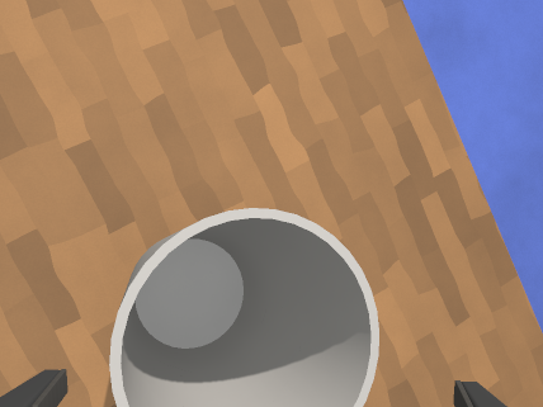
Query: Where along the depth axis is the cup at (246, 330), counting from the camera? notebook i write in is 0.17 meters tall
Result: 0.264 meters
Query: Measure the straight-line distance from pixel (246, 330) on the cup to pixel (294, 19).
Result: 0.159 meters
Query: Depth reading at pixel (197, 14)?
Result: 0.278 meters
